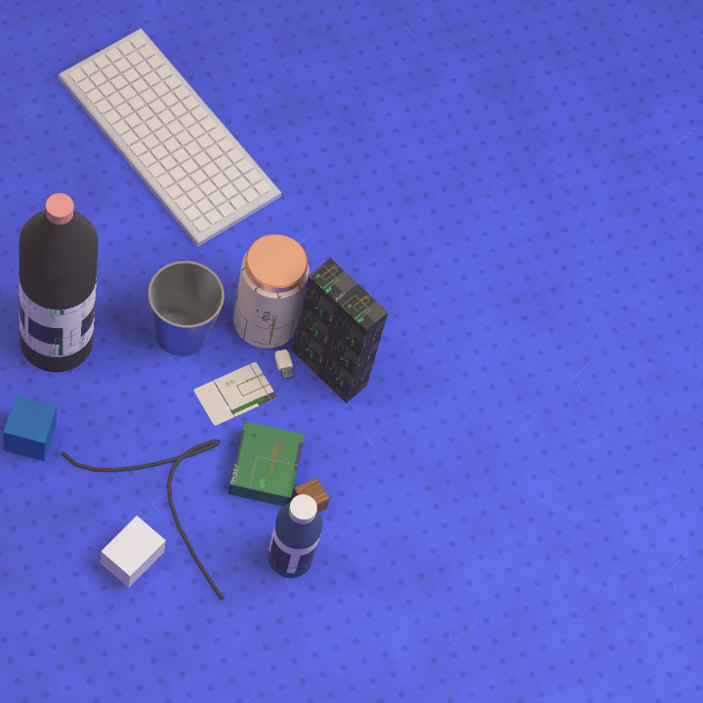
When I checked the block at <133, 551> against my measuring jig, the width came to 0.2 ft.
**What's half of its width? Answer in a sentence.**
That would be 0.1 ft.

